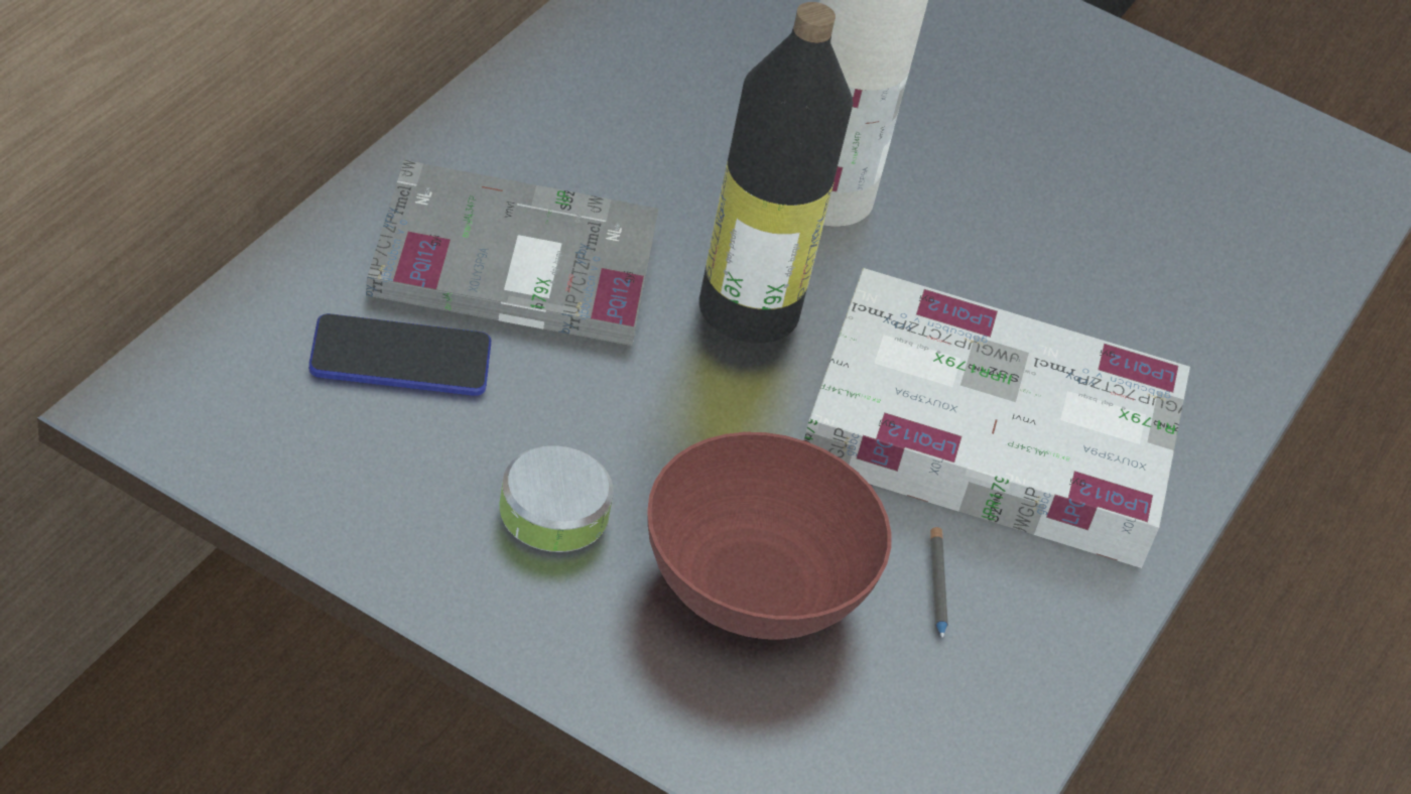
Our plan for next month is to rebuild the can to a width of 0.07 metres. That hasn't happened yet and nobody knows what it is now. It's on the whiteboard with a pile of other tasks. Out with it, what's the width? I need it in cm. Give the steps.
Distance from the camera ≈ 182.4 cm
Opposite edges: (502, 488), (609, 509)
Apparent size = sqrt((609 - 502)^2 + (509 - 488)^2) = 109 px
Focal length ≈ 2410 px
Physical size = distance from the camera * apparent size / focal length = 182.4 * 109 / 2410 = 8.2 cm
